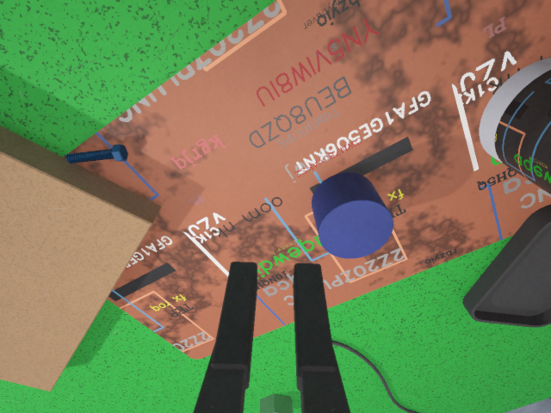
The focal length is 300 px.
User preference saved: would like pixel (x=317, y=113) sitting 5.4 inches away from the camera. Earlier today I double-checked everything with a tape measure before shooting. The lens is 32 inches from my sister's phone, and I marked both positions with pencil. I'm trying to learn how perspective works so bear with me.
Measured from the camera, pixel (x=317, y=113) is 6.9 inches away.
